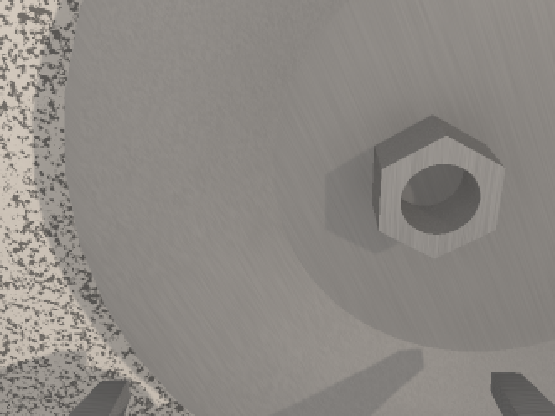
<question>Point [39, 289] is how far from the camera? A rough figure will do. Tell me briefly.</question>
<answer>The camera is separated from point [39, 289] by 15 centimetres.</answer>
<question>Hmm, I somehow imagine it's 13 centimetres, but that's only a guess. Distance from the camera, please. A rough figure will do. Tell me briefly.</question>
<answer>The camera sees point [39, 289] at a depth of 15 centimetres.</answer>
